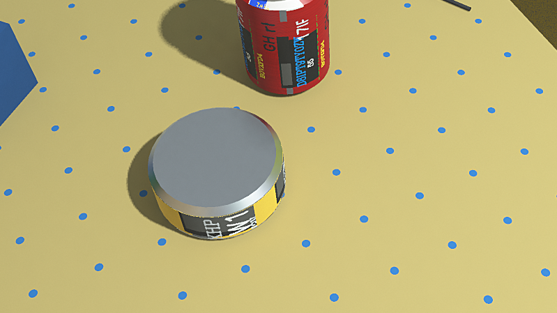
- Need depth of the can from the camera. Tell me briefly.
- 45.4 cm.
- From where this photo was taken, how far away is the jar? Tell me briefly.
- The depth is 46.6 cm.
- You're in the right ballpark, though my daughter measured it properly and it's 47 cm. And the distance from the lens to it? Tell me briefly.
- That's 47 cm.
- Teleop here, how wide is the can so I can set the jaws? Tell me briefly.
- 8.3 cm
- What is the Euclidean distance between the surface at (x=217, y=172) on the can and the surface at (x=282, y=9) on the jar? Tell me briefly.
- It comes to 11.1 cm.
